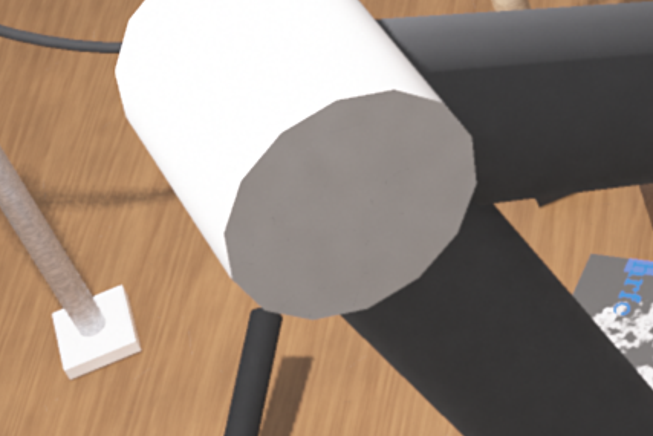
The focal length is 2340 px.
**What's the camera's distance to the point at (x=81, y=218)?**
175.2 centimetres.

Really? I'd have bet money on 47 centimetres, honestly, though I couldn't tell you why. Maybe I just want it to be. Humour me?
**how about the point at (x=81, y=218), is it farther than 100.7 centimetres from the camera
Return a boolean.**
True

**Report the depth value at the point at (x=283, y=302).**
82.4 centimetres.

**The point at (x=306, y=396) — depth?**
156.3 centimetres.

